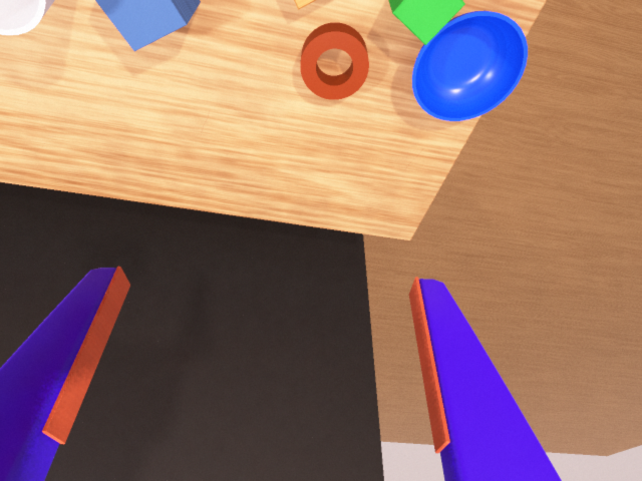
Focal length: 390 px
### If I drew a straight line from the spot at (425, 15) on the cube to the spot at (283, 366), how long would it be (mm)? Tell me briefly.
About 504 mm apart.

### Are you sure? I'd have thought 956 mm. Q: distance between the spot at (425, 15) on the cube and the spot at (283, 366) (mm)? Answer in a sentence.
My estimate is 504 mm.

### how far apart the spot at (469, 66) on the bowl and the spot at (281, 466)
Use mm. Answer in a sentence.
I get 521 mm.

